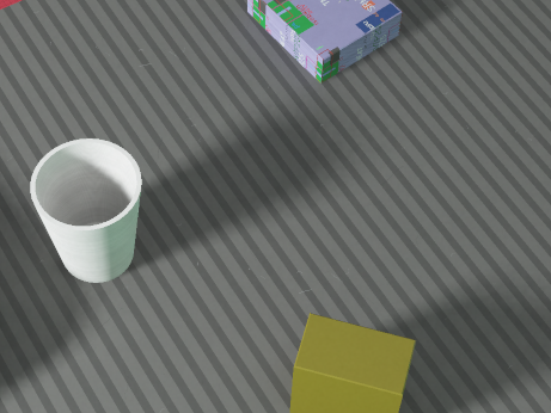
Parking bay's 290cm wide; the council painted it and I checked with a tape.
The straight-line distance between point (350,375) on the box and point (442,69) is 30.1cm.
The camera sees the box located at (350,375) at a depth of 74cm.
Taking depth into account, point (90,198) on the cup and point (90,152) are 4.5cm apart.
